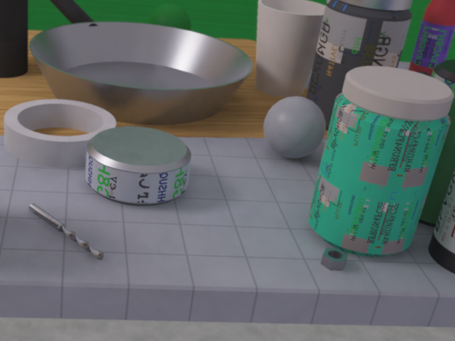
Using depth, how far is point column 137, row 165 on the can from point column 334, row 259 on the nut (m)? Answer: 0.161 meters
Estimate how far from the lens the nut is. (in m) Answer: 0.495 meters
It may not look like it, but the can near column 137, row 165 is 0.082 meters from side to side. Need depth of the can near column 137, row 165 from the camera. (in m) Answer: 0.536 meters
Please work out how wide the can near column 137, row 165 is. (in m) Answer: 0.082 meters
